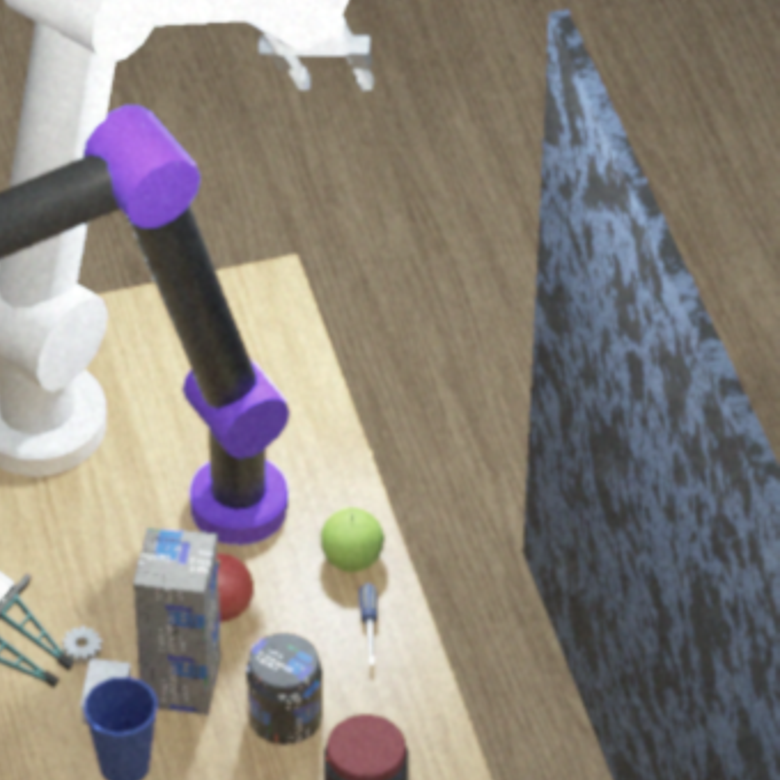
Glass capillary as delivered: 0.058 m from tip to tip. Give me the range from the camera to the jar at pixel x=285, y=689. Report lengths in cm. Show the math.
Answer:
Physical size ≈ 11.0 cm
Edge pixels: (284, 634), (284, 744)
Apparent size = 744 − 634 = 110 px
Focal length ≈ 4030 px
Distance from the camera = focal length × physical size / apparent size = 4030 × 11.0 / 110 = 403.0 cm
